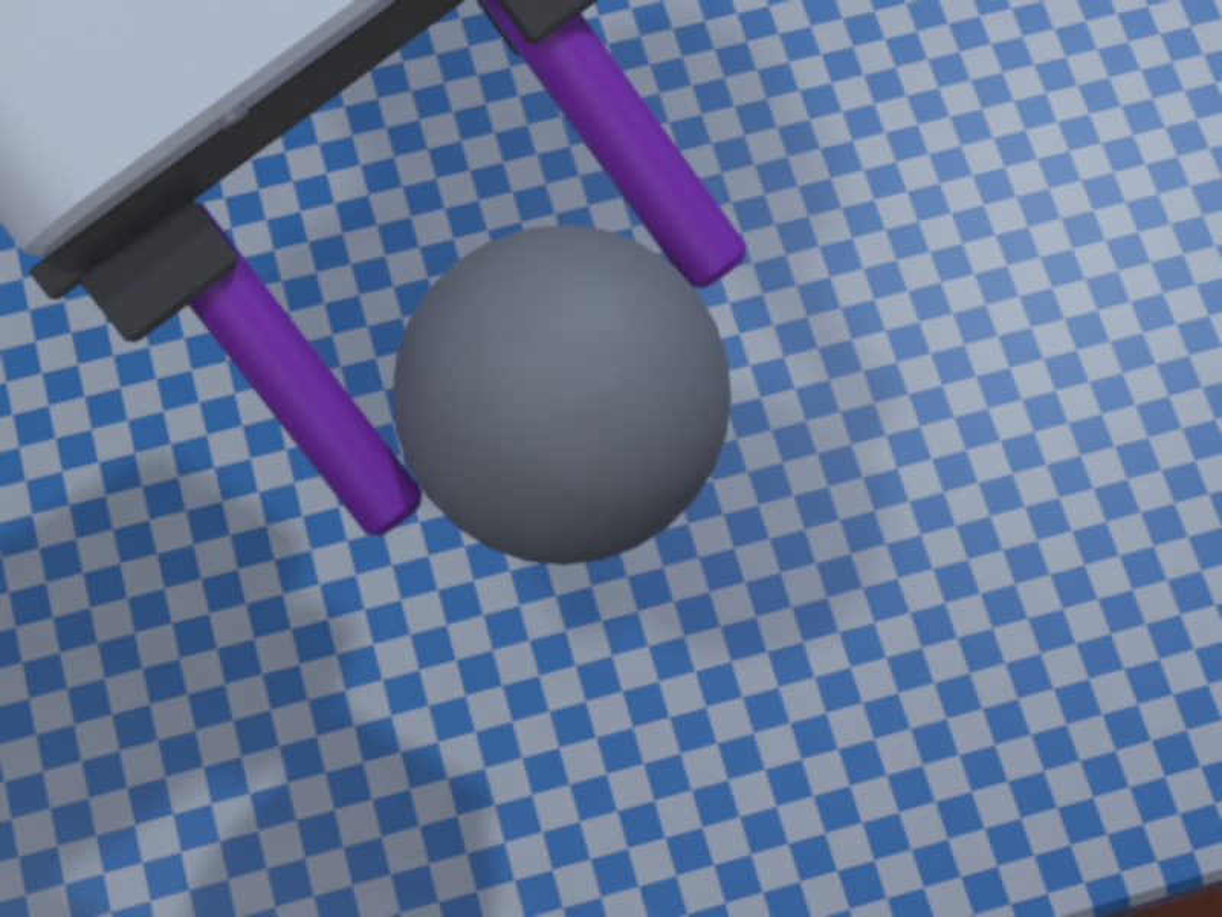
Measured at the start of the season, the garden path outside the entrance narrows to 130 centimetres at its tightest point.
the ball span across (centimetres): 5
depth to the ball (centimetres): 32
